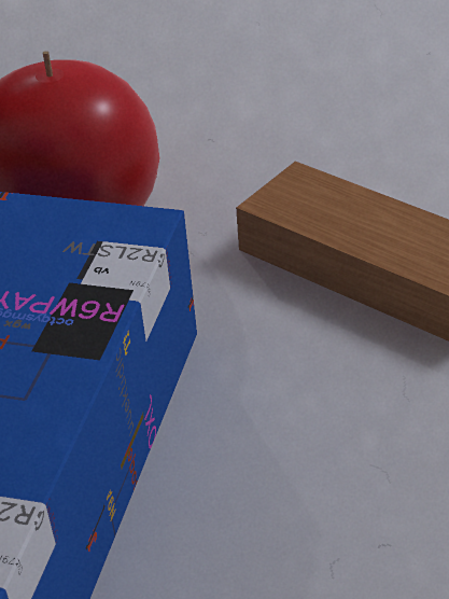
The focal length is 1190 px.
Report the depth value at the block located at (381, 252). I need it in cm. 47.1
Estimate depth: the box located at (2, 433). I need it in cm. 35.3
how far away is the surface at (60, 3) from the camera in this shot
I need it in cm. 70.6
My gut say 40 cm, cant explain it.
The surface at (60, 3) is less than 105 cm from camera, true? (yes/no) Yes
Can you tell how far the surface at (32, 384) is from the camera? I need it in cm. 36.8
